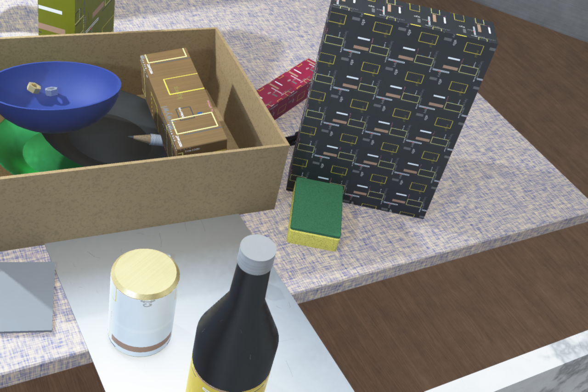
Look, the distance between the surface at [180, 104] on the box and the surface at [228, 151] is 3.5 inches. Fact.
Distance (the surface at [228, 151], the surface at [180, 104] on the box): 3.5 inches
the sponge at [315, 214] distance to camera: 31.6 inches
